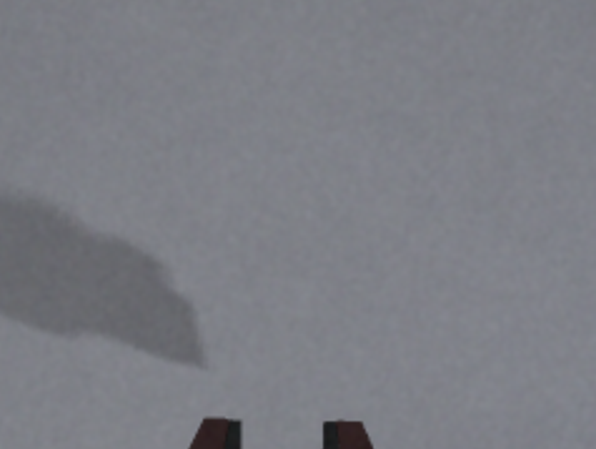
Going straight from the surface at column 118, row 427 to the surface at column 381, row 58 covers 0.117 meters.
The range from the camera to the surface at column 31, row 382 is 0.193 meters.
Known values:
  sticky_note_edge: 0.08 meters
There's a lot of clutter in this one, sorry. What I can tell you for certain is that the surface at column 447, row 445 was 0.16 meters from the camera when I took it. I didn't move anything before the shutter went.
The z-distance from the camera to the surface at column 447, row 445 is 0.16 meters.
